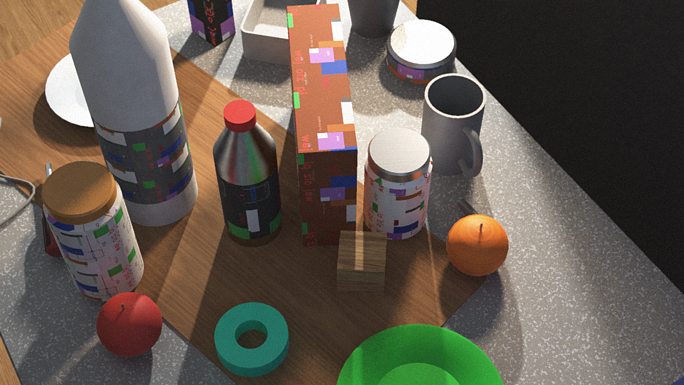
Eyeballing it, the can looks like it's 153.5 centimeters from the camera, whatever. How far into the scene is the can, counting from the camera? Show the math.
Real span ≈ 8.3 cm
Opposite edges: (387, 49), (455, 54)
Apparent span = sqrt((455 - 387)^2 + (54 - 49)^2) = 68 px
Focal length ≈ 920 px
Depth = focal length * real span / apparent span = 920 * 8.3 / 68 = 112.3 cm
